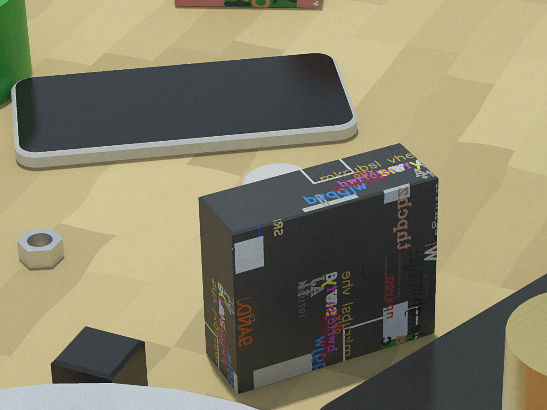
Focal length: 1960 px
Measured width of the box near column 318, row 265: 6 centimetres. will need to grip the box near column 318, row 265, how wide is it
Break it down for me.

Physical size ~ 6.0 cm (your figure)
So the width is 6.0 cm.
